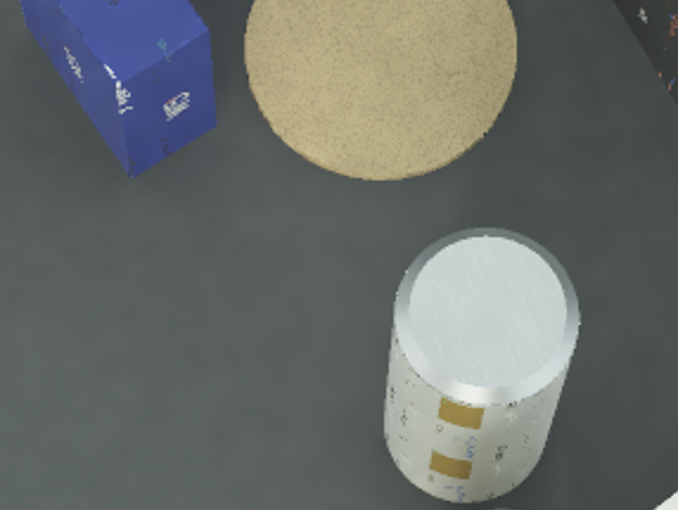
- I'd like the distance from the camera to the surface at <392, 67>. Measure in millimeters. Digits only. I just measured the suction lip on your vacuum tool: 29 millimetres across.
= 1048
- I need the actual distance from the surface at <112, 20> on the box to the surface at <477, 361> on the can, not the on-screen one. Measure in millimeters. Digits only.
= 169
